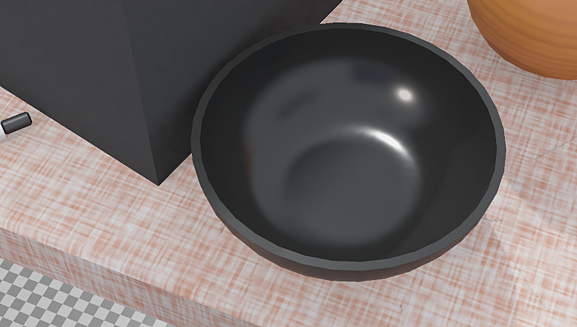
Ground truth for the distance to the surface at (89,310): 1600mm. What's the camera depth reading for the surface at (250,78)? 405mm
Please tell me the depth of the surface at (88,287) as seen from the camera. 410mm
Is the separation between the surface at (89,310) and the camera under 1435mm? No
